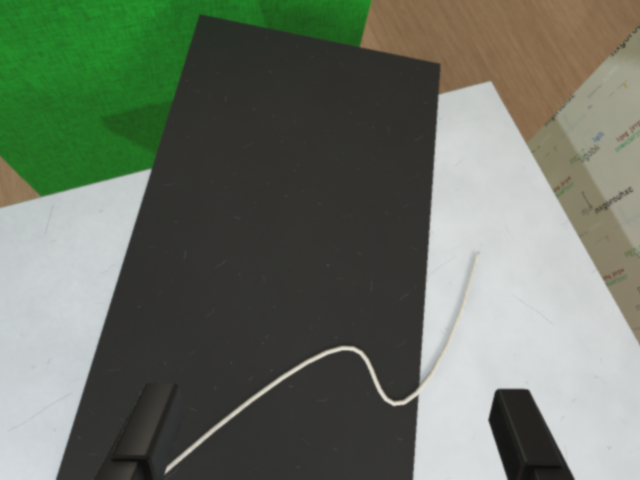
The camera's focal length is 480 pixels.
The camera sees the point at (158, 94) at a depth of 76.1 centimeters.
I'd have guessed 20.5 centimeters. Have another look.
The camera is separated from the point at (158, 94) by 76.1 centimeters.
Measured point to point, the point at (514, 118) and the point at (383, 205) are 116.6 centimeters apart.
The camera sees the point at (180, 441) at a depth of 35.8 centimeters.
